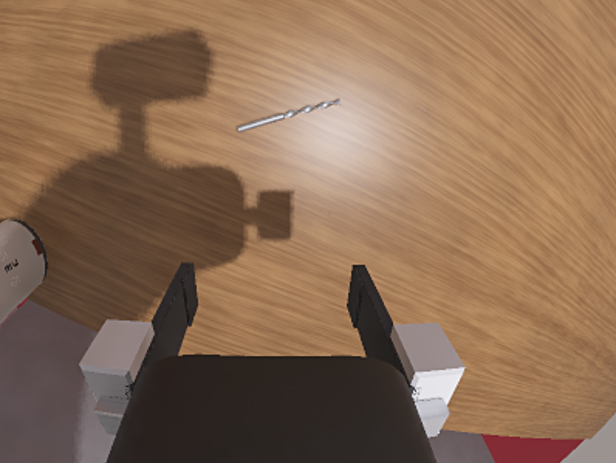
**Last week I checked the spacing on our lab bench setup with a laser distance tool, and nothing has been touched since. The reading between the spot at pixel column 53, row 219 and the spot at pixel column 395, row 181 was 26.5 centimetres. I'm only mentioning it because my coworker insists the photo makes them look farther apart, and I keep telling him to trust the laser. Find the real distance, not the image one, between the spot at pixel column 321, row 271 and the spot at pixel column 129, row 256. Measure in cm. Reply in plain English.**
14.9 centimetres

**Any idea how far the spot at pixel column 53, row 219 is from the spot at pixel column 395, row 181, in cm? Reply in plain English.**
You said it's 26.5 centimetres.

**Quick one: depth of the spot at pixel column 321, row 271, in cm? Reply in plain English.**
The depth is 25.1 centimetres.

